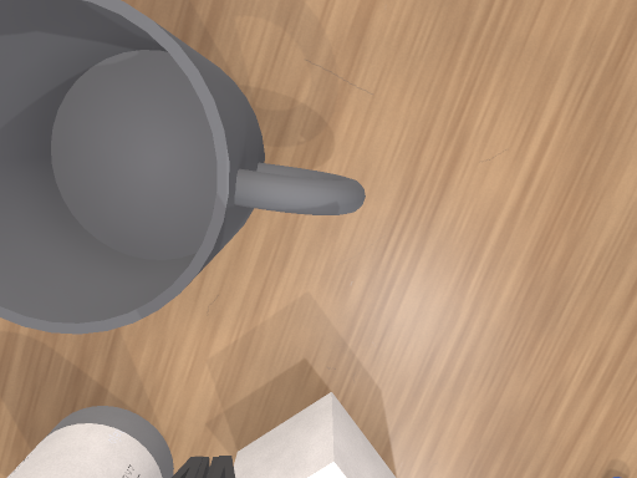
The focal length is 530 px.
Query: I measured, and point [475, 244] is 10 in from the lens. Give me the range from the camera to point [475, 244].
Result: 10 in
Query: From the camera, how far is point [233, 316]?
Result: approx. 10.3 in
